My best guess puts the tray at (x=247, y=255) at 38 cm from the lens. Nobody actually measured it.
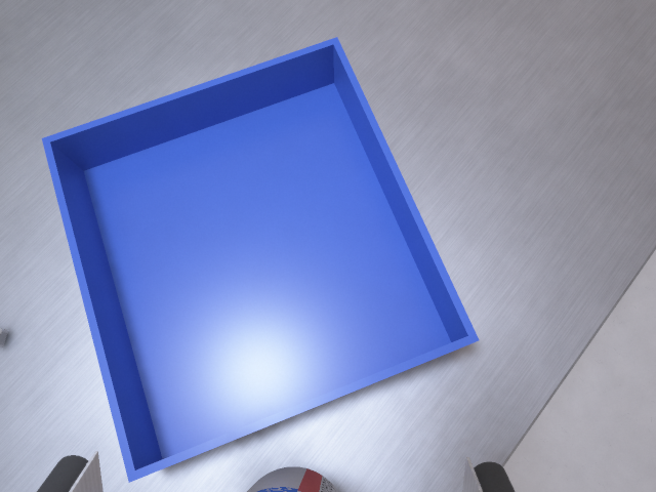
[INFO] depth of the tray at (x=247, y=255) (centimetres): 34
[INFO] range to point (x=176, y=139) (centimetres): 37
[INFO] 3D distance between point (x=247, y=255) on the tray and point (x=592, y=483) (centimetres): 106
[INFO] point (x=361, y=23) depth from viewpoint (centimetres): 39
